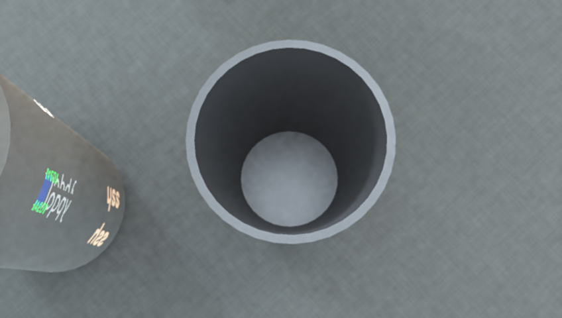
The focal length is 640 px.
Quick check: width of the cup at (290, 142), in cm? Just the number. 7.3
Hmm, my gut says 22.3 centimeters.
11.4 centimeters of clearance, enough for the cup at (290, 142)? yep
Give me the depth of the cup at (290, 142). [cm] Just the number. 30.2
